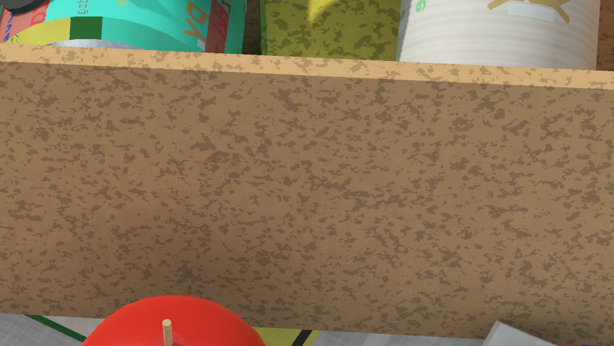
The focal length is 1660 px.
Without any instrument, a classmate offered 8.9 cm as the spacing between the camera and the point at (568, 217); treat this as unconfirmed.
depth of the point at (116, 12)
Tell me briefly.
The camera is 53.4 cm from the point at (116, 12).

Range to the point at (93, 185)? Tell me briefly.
Roughly 51.1 cm from the viewpoint.

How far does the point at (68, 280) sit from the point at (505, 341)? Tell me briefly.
~14.4 cm

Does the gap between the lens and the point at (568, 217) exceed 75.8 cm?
Nope

